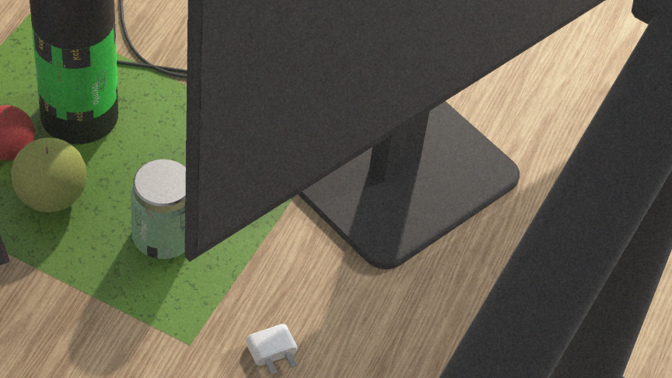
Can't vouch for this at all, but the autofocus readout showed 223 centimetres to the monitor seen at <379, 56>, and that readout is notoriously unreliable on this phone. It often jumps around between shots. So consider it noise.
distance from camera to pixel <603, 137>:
108 centimetres
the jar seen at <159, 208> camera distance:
171 centimetres
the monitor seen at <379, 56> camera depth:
164 centimetres
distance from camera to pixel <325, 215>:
183 centimetres
